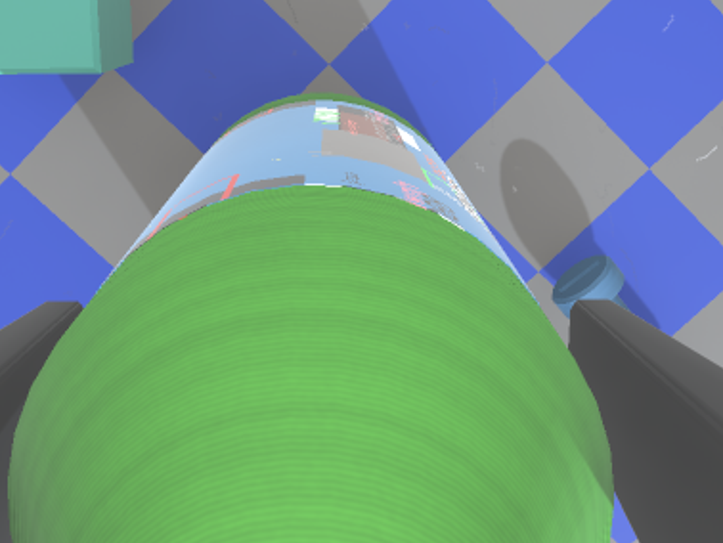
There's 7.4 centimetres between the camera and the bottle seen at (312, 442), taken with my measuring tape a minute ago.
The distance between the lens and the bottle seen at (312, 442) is 7.4 centimetres.
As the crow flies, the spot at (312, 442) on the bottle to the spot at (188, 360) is 1.5 centimetres.
